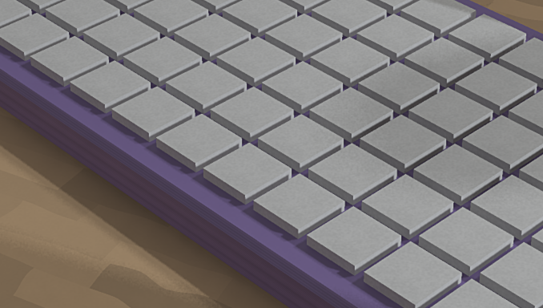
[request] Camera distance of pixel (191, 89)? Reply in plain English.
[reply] 0.396 metres from the camera.
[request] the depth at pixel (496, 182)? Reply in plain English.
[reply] Somewhere near 0.364 metres.
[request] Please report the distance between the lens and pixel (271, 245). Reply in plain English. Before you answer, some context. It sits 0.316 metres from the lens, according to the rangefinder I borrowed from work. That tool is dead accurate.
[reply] I'll go with the given 0.316 metres.
